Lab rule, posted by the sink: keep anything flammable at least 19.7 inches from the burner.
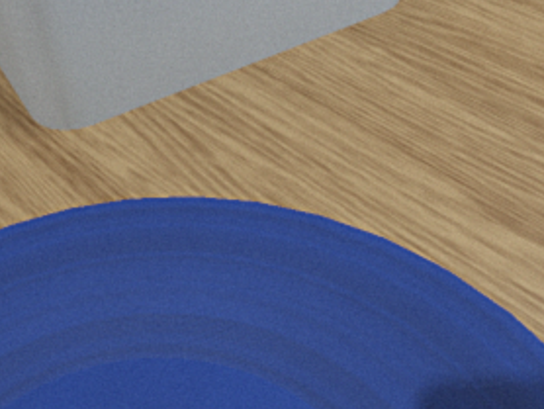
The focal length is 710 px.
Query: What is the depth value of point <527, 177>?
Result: It's roughly 10.3 inches from the lens.
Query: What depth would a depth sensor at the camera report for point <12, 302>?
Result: 8 inches or so.
